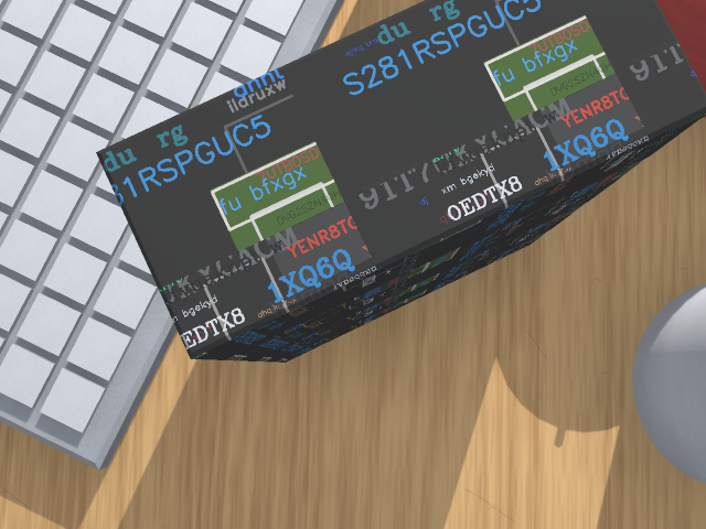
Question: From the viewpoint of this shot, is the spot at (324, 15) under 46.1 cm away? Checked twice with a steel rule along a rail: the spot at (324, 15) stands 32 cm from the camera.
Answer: yes

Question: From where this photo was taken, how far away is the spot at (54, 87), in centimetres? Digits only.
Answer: 31.4

